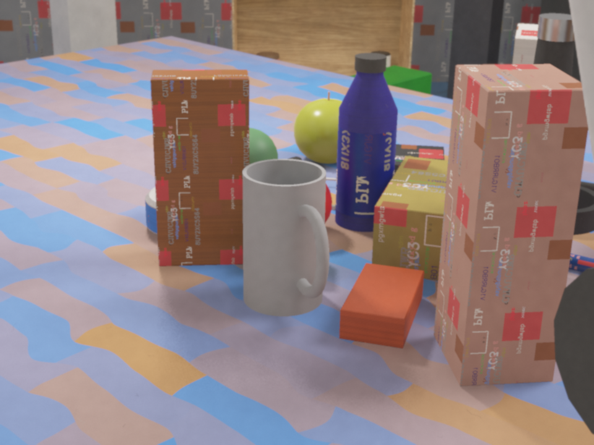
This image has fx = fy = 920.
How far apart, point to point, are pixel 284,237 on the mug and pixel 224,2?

146.3 inches

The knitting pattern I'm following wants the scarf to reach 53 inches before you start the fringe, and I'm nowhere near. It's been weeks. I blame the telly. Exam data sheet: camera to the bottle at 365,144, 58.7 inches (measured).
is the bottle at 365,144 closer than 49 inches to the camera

nope

